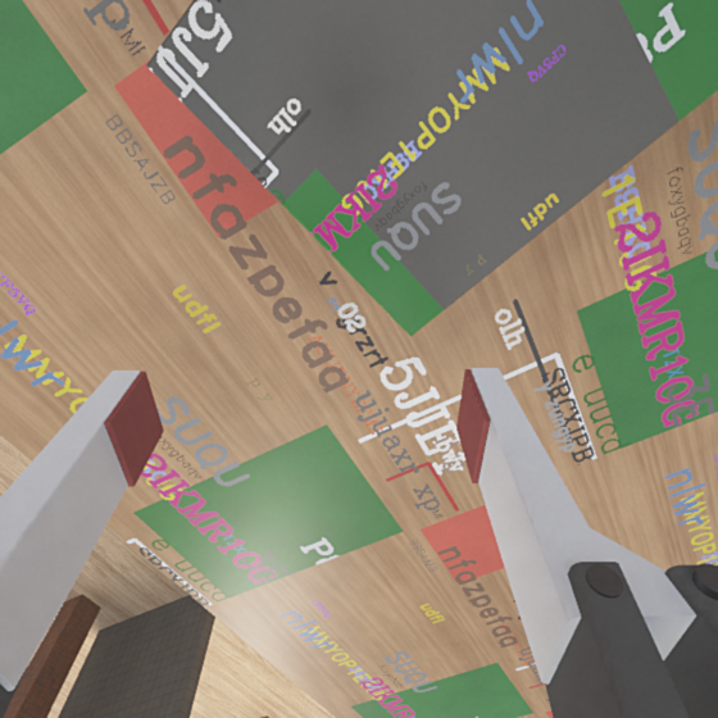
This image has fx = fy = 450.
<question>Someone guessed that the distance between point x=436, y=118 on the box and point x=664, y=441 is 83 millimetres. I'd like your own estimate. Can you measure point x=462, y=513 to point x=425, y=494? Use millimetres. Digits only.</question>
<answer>26</answer>
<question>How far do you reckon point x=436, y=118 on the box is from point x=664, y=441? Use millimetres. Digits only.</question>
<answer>198</answer>
